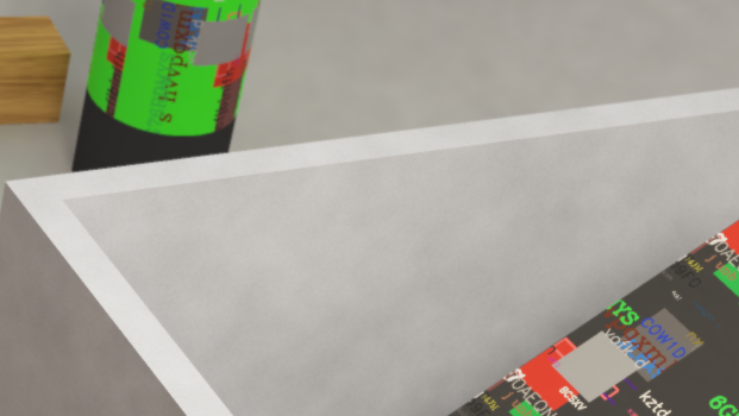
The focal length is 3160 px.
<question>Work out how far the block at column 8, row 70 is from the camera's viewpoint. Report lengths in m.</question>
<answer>1.259 m.</answer>
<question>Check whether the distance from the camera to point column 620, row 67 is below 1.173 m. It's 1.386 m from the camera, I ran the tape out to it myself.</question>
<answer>No.</answer>
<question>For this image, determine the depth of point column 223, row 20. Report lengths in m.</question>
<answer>1.163 m.</answer>
